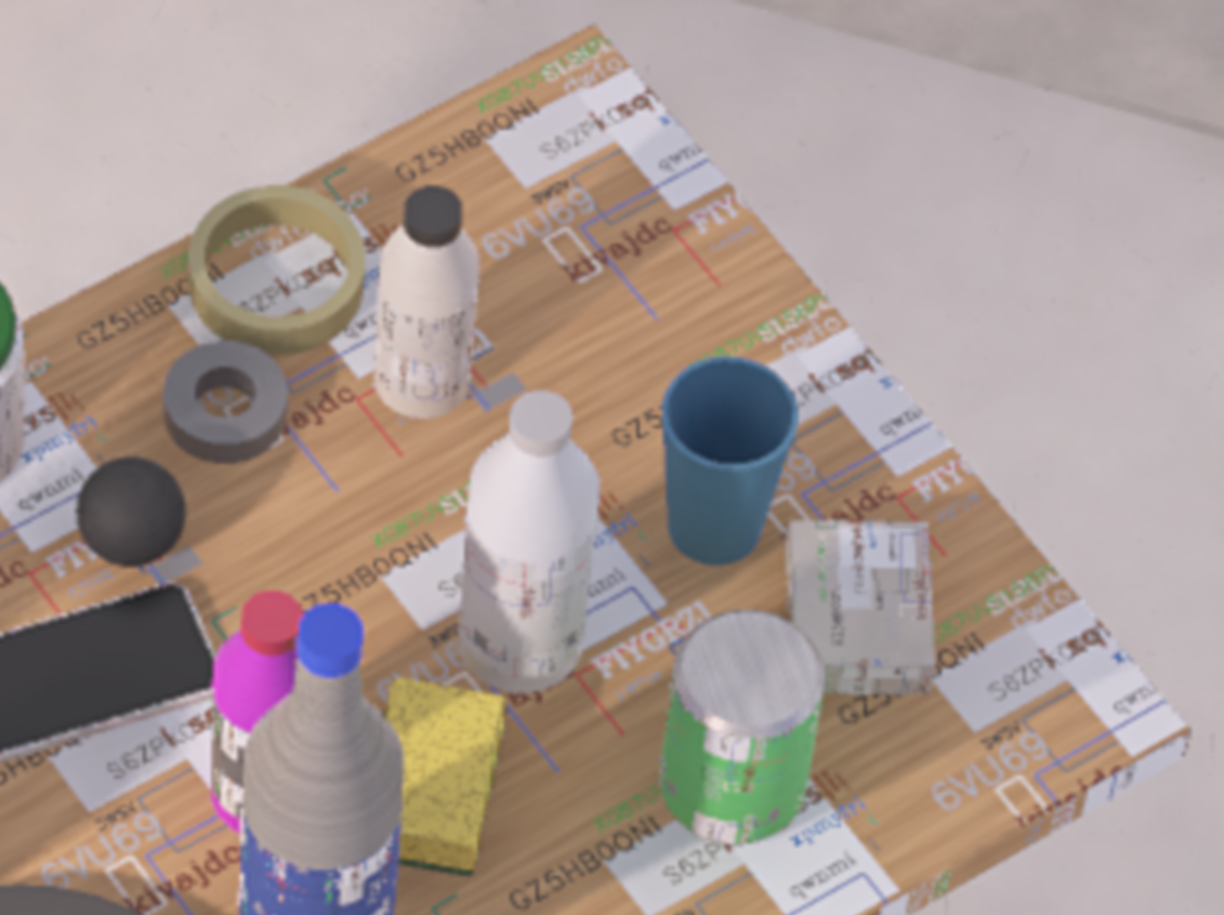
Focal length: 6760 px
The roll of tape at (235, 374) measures 0.06 m across.
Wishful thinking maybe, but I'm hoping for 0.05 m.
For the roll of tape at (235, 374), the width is 0.06 m.
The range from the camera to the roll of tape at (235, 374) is 3.51 m.
